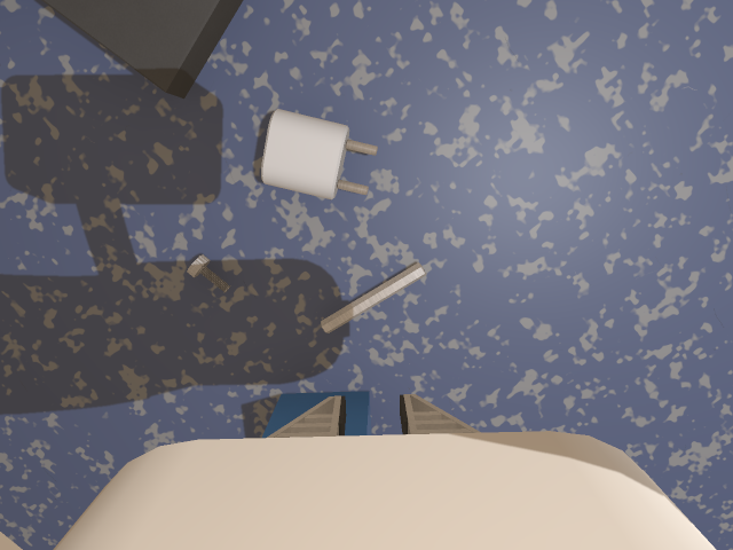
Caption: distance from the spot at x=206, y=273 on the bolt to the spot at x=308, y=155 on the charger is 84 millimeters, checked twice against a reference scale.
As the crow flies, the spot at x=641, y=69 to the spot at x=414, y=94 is 108 millimeters.
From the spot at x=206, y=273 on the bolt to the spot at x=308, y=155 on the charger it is 84 millimeters.
